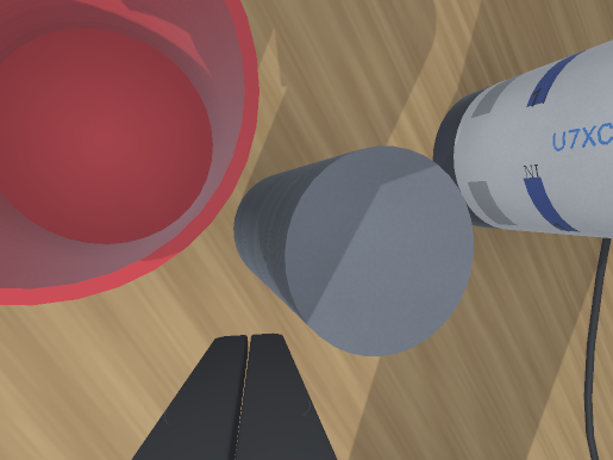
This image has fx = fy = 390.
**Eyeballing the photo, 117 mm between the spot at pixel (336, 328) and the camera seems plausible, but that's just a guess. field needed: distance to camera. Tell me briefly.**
87 mm from the camera.

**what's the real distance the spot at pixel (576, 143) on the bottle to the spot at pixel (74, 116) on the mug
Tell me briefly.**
Close to 166 mm.

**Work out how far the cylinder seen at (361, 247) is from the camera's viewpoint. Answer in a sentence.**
The depth is 87 mm.

